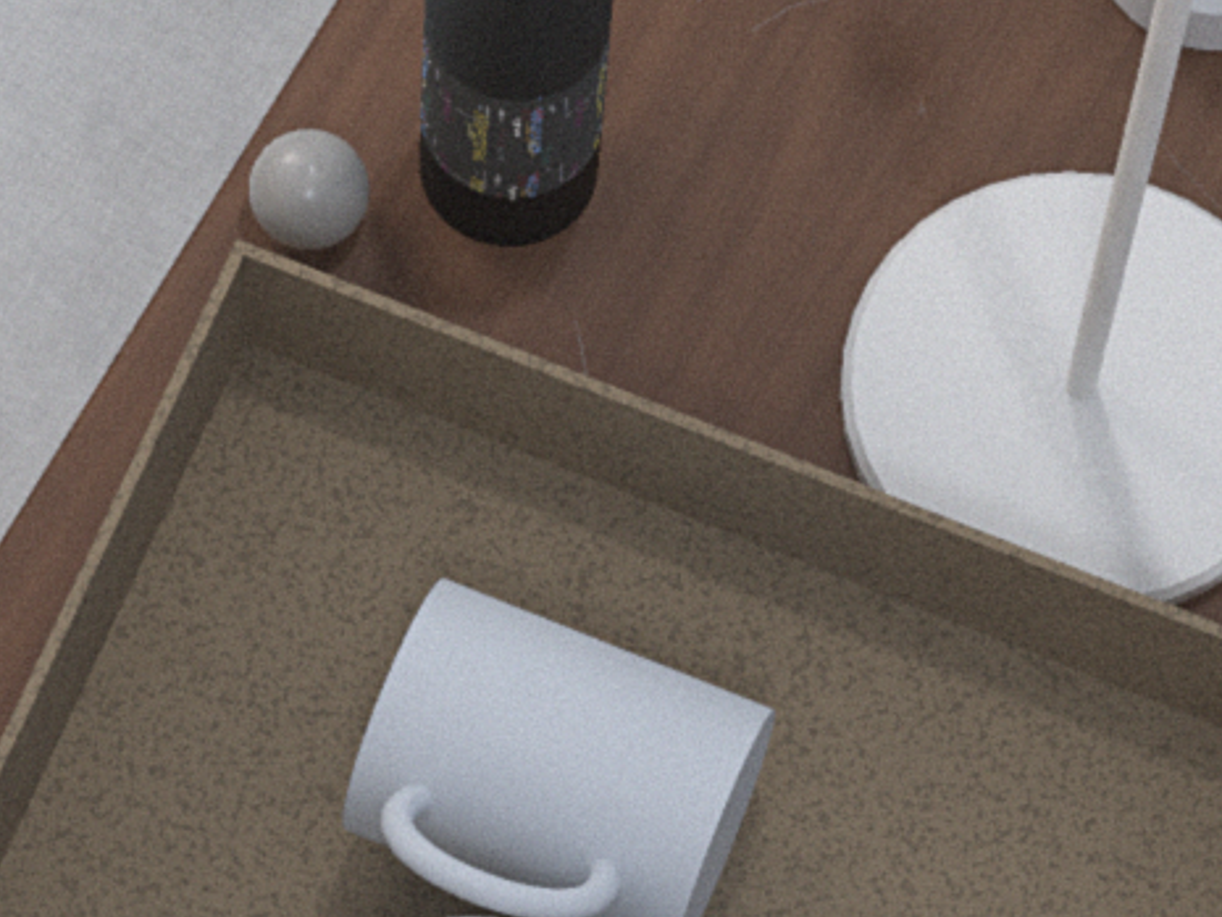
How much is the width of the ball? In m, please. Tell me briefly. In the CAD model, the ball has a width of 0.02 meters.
Using the given value, 0.02 meters.
